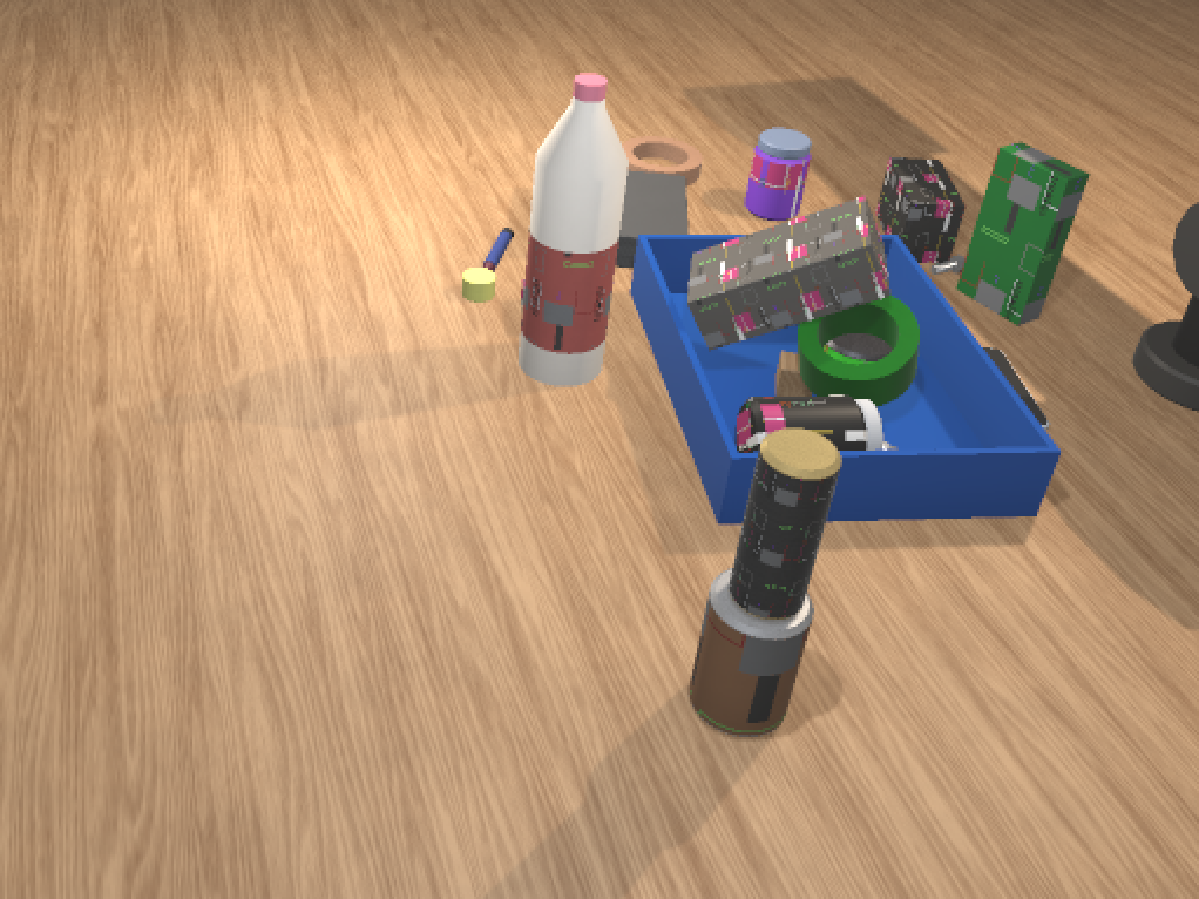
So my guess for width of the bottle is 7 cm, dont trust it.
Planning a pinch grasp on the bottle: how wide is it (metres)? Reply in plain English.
Width-wise, the bottle comes in at 0.08 meters.

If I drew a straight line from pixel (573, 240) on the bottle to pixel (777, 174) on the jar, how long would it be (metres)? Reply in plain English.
In the real scene, pixel (573, 240) on the bottle and pixel (777, 174) on the jar are separated by 0.49 meters, point to point.

